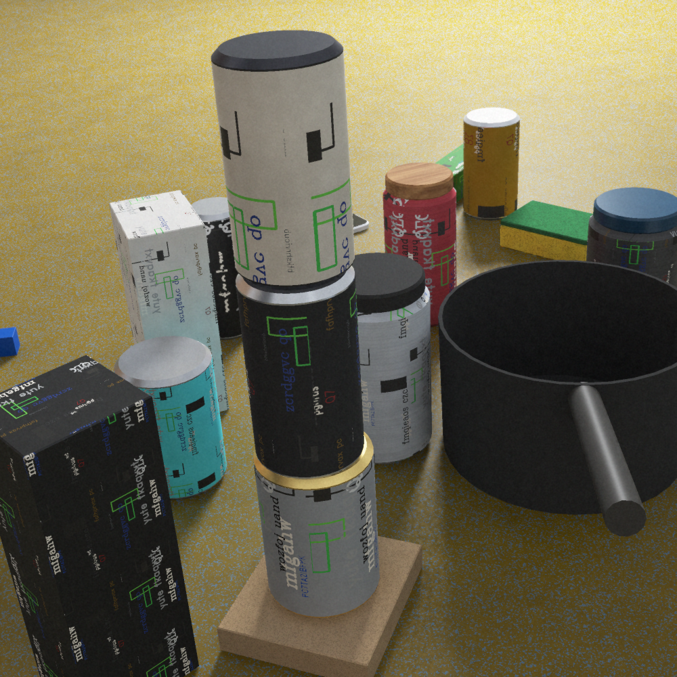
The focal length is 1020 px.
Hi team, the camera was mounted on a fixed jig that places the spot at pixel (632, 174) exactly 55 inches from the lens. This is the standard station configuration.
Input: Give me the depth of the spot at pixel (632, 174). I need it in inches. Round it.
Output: Using the given value, 55 inches.
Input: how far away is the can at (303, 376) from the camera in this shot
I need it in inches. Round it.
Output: 23 inches from the camera.
